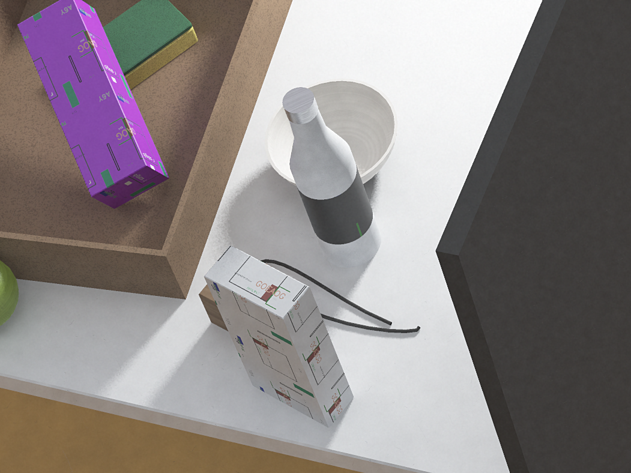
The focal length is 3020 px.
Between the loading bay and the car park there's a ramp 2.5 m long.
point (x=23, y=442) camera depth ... 3.74 m
